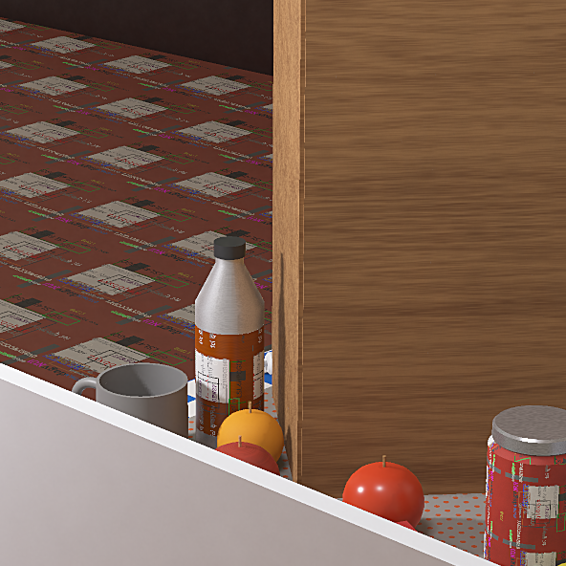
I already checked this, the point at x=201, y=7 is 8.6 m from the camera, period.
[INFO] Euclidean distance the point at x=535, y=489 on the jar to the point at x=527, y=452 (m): 0.04
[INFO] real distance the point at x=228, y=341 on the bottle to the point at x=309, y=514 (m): 0.83
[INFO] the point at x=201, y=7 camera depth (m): 8.6
